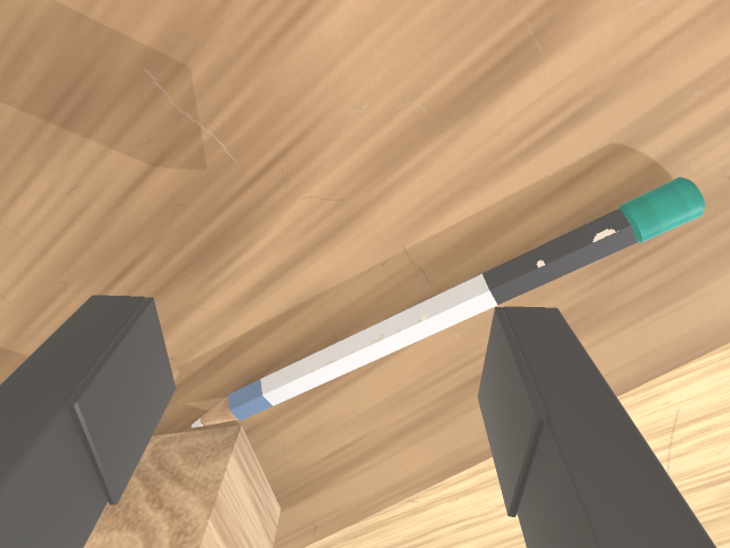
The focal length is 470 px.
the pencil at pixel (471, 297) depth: 11 cm
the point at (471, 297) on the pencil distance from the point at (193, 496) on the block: 9 cm
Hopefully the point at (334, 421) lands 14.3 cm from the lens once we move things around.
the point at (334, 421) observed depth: 14.5 cm
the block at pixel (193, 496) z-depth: 12.6 cm
